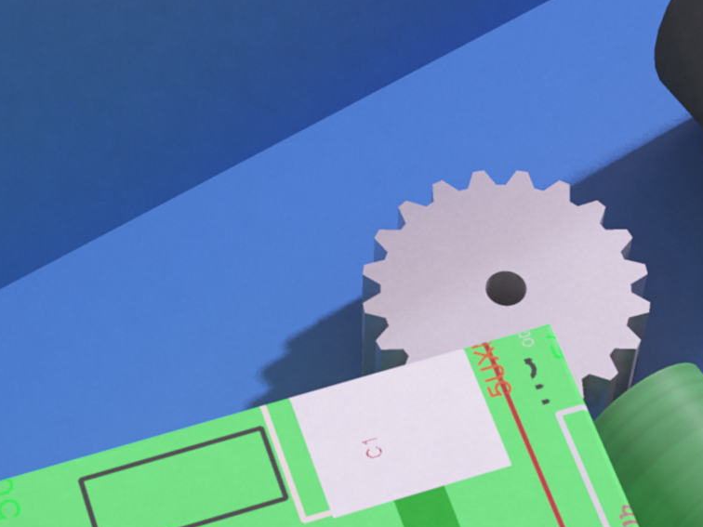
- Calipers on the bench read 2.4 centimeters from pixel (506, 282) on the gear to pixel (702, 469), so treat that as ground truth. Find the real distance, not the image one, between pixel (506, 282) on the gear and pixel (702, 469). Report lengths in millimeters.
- 24 millimetres
